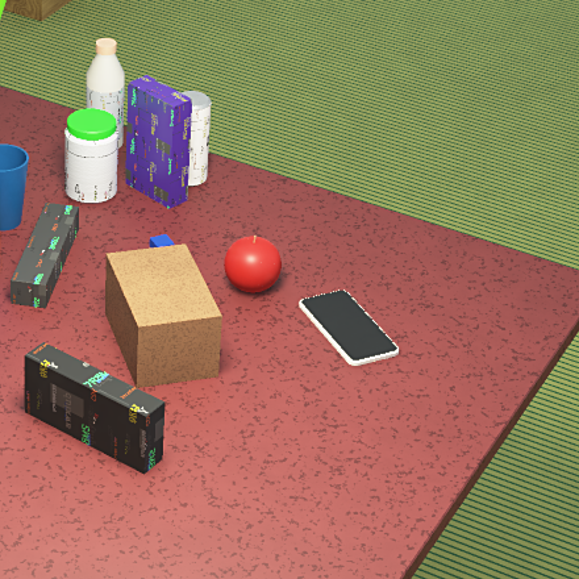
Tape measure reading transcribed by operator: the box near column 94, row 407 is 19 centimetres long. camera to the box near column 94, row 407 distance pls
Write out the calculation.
Physical size = 19.0 cm, as given
Endpoints: (24, 370), (163, 442)
Size in pixels = √((163 - 24)² + (442 - 370)²) = 157 px
Focal length ≈ 1890 px
Distance from the camera = focal length · physical size / size in pixels = 1890 · 19.0 / 157 = 228.7 cm
